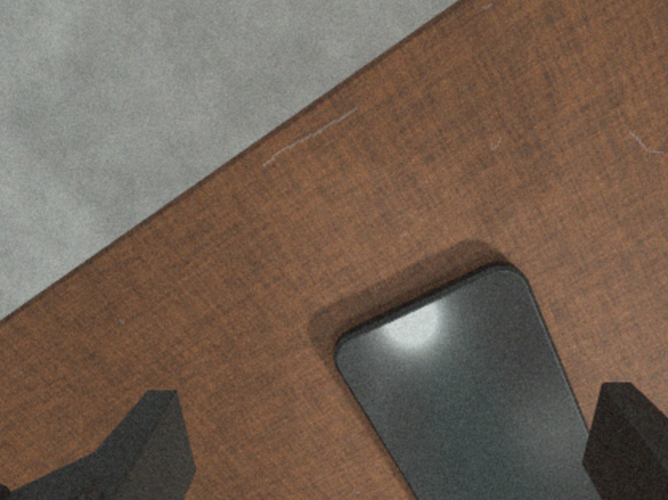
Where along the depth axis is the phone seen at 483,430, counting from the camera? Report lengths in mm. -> 170 mm
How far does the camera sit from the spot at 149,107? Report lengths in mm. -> 879 mm
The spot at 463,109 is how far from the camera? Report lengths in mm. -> 148 mm
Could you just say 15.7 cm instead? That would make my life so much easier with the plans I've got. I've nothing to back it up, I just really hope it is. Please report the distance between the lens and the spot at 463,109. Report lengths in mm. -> 148 mm
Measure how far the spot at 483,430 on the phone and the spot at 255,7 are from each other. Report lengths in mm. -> 828 mm
